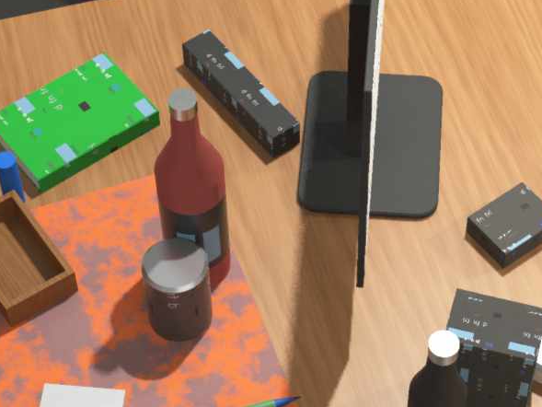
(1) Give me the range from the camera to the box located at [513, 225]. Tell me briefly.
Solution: Close to 1.97 meters.
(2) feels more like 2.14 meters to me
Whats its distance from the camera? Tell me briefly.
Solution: Close to 1.97 meters.
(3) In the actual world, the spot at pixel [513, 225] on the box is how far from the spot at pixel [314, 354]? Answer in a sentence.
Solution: That's roughly 0.28 meters.
